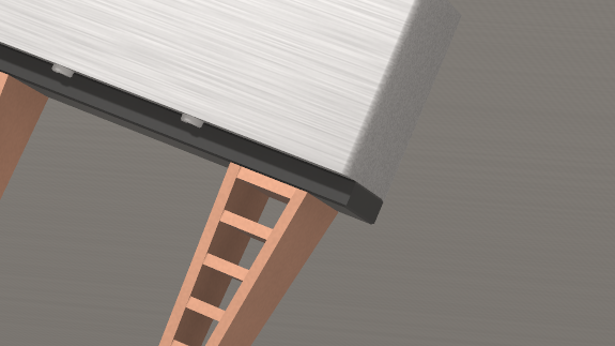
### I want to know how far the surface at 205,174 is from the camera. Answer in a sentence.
Measured from the camera, the surface at 205,174 is 1371 mm away.

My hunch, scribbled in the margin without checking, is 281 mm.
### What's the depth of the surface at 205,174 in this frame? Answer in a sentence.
In camera coordinates, the surface at 205,174 has a depth of 1371 mm.

